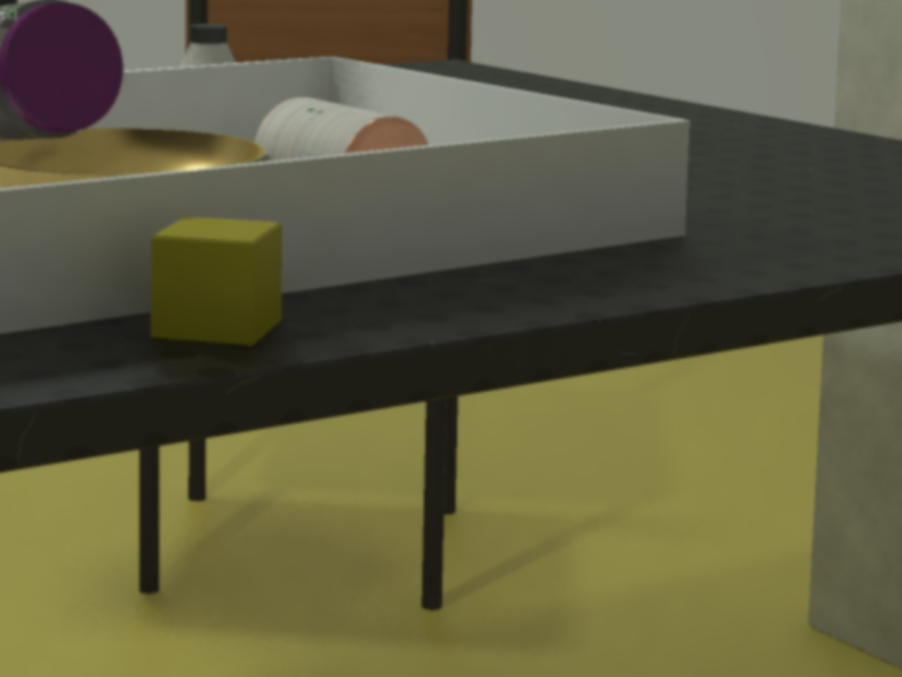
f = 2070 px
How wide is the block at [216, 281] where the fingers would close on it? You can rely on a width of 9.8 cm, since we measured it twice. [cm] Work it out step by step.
Actual size ≈ 9.8 cm, as given
No estimate is needed, so the answer is 9.8 cm.
